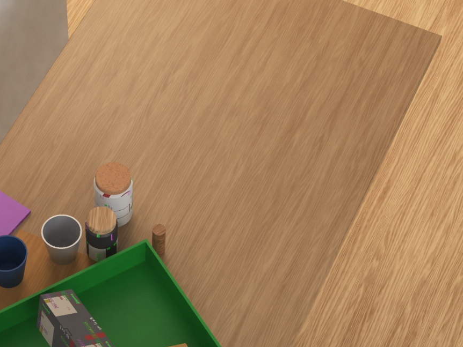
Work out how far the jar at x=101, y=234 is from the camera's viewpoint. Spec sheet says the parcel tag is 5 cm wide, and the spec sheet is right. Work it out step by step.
Real span ≈ 6.1 cm
Edge pixels: (86, 235), (117, 234)
Span in the image = √((117 − 86)² + (235 − 234)²) = 31 px
Focal length ≈ 1510 px
Depth = focal length × real span ÷ span in the image = 1510 × 6.1 ÷ 31 = 297.1 cm
